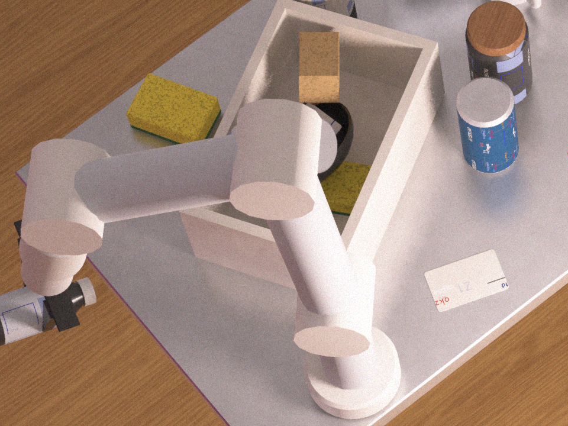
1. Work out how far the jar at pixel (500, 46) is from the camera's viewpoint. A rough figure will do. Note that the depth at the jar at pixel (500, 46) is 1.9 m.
1.9 m
